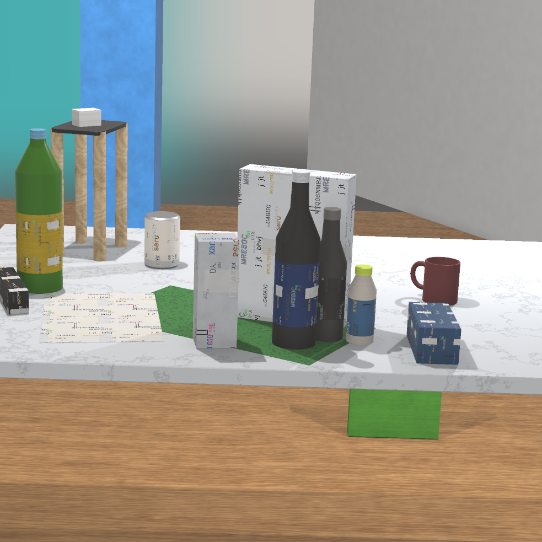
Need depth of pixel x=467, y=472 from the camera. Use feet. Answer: 11.1
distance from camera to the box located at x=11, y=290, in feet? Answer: 7.2
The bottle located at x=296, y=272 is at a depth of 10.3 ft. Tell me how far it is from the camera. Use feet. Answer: 10.3
